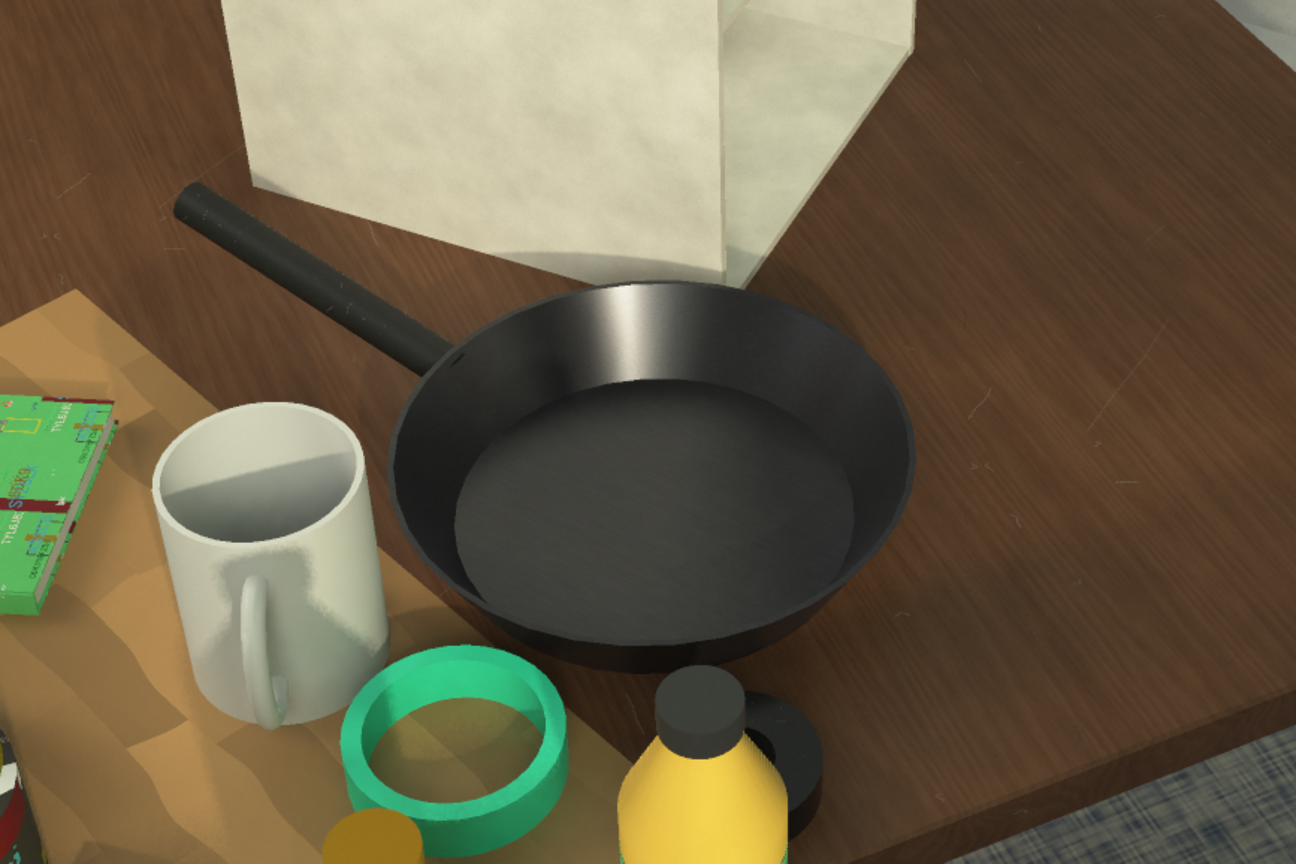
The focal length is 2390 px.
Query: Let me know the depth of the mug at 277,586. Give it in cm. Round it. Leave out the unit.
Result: 97
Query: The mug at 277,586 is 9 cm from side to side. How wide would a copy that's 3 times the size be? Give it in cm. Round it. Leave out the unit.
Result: 27
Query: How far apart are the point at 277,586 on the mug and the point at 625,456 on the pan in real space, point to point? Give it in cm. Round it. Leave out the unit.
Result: 24
